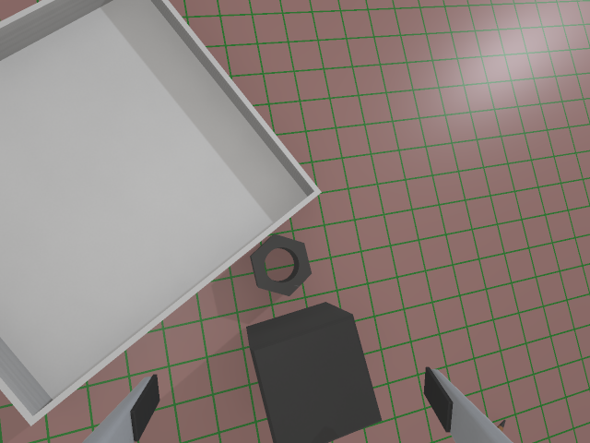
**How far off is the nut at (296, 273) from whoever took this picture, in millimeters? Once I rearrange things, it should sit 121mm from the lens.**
152mm

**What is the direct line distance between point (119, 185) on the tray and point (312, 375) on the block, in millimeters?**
119mm

